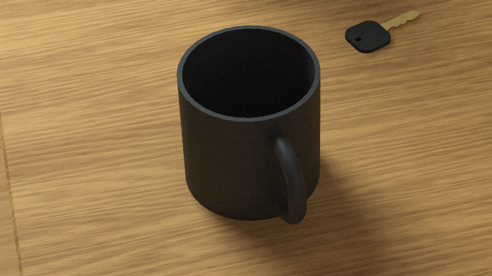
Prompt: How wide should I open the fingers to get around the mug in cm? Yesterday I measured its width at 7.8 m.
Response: About 7.8 centimeters, going by the photo. Is 7.8 m a typo?

